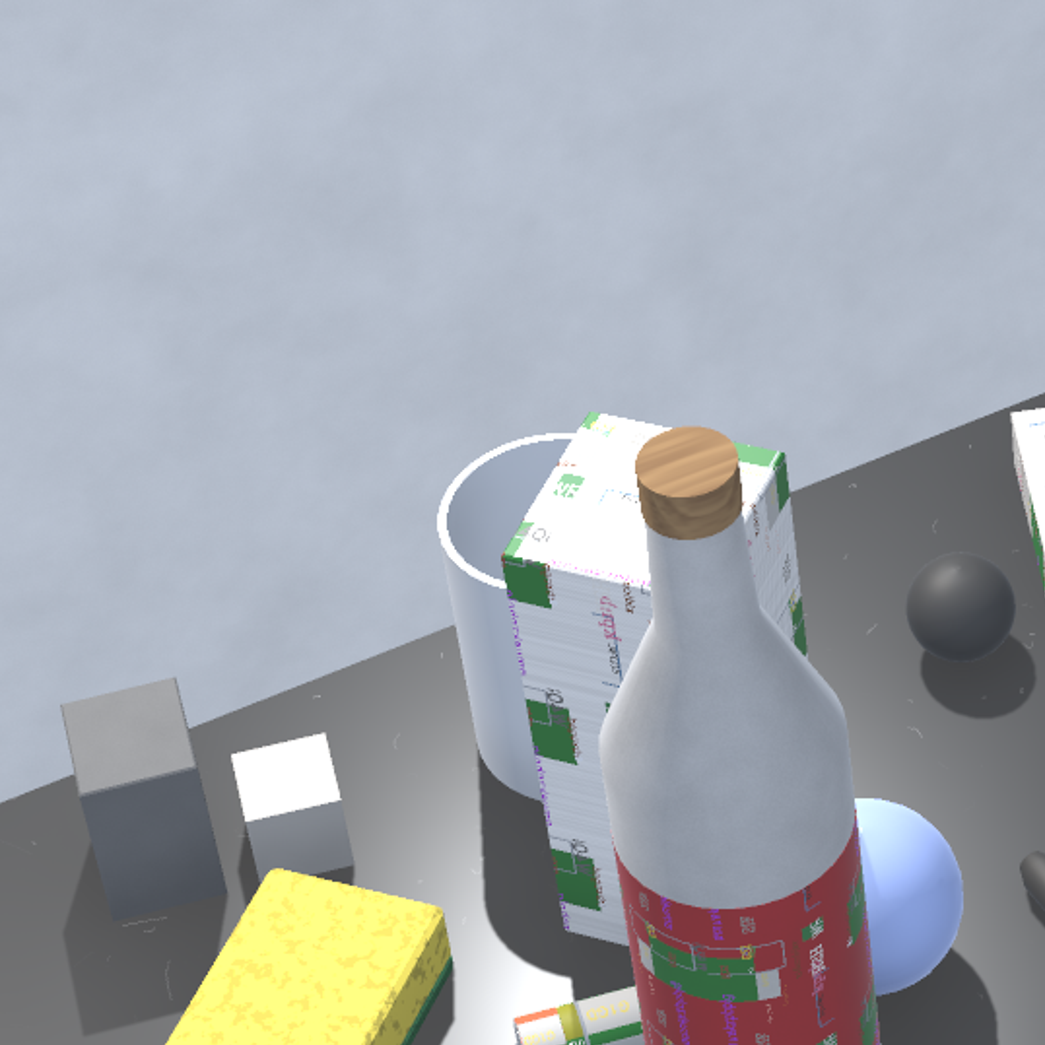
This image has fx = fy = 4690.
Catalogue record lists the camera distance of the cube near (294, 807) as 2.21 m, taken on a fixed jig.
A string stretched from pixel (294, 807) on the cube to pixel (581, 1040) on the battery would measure 0.2 m.
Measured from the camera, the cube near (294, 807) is 2.21 m away.
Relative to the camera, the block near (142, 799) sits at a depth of 2.18 m.
